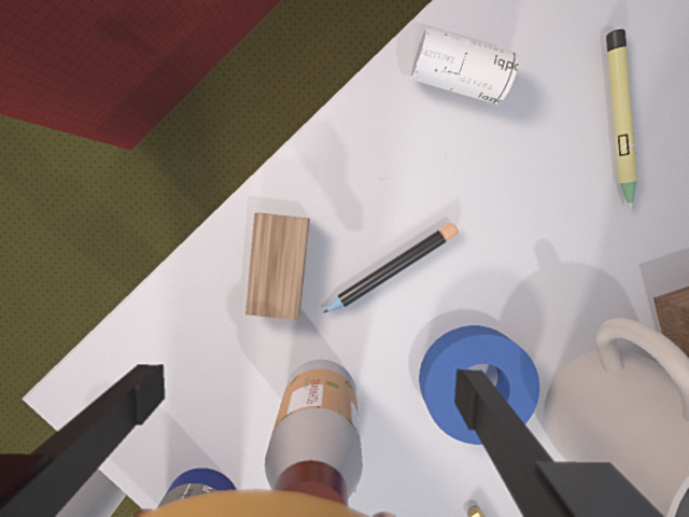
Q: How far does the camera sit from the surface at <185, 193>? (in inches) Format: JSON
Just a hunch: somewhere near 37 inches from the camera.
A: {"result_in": 34.2}
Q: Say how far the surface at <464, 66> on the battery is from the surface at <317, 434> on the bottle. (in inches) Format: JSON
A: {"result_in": 7.5}
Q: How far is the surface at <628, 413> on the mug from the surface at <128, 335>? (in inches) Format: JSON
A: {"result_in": 10.8}
